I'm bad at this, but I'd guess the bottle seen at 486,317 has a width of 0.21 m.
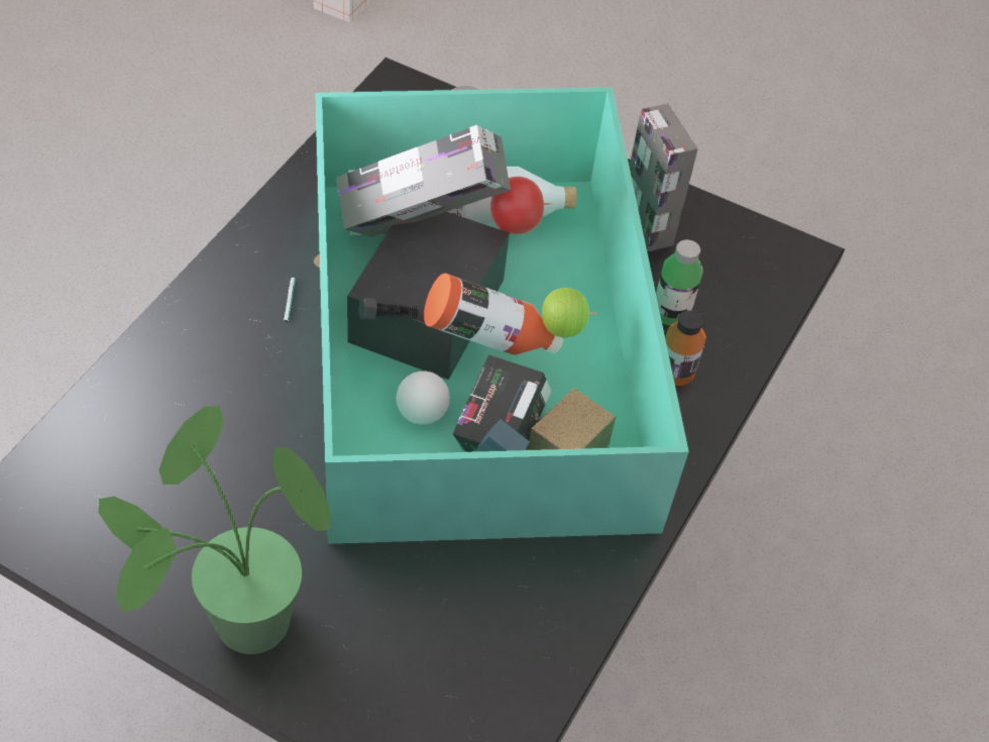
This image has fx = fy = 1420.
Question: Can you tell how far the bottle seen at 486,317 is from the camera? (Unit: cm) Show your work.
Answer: True span ≈ 6.6 cm
Edges: (486, 345), (504, 293)
Span in the image = √((504 - 486)² + (345 - 293)²) = 55 px
Distance = focal length × true span / span in the image = 1420 × 6.6 / 55 = 170.4 cm
